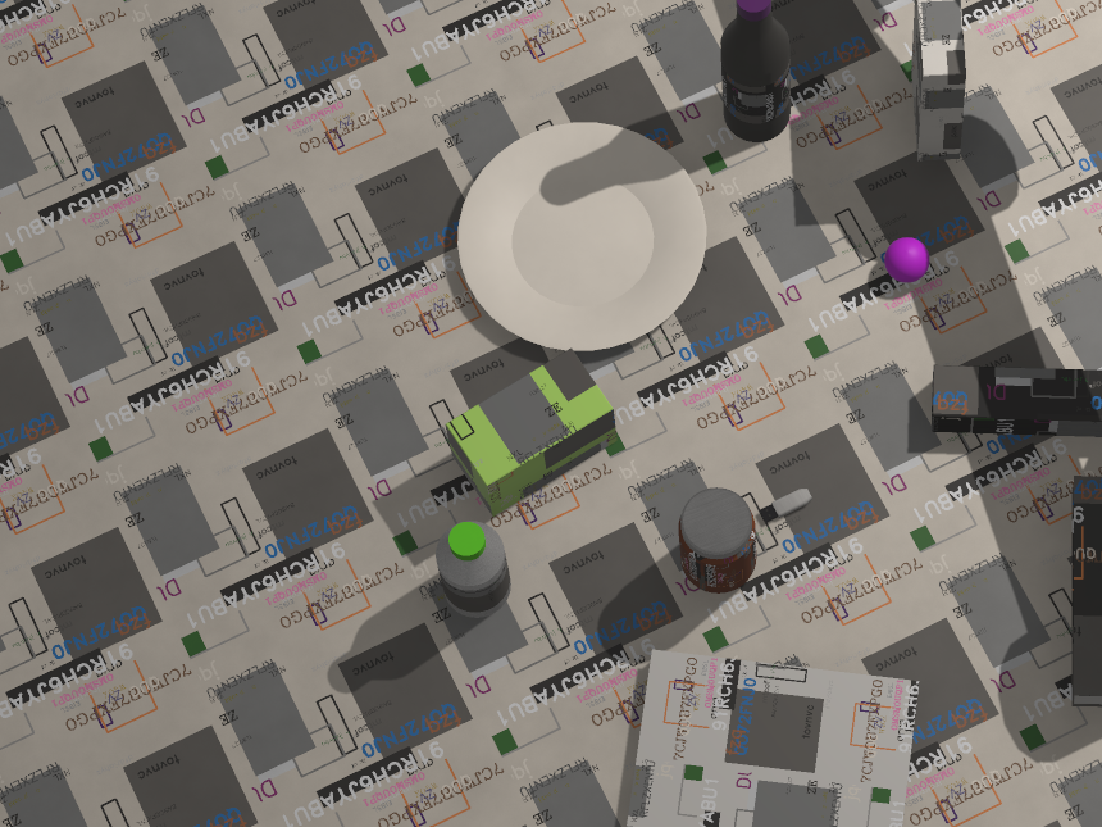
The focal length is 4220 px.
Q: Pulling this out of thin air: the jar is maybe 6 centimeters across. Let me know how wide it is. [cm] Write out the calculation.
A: Depth ≈ 351.3 cm
Edge pixels: (679, 540), (755, 540)
Apparent size = 755 - 679 = 76 px
Physical size = depth · apparent size / focal length = 351.3 · 76 / 4220 = 6.3 cm
